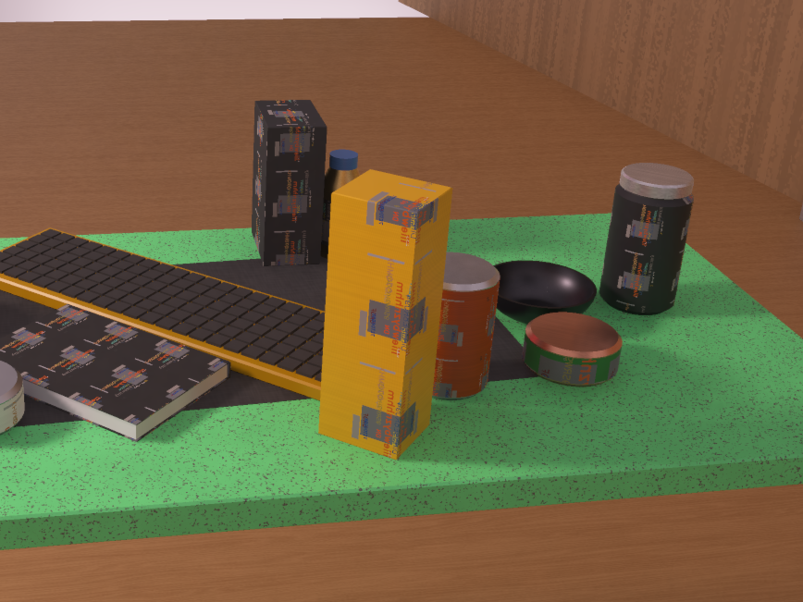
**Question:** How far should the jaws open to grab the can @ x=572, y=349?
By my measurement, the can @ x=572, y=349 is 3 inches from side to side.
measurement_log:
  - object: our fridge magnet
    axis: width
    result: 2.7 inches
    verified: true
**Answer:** Using the given value, 3 inches.

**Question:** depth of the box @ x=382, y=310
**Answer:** 33.2 inches.

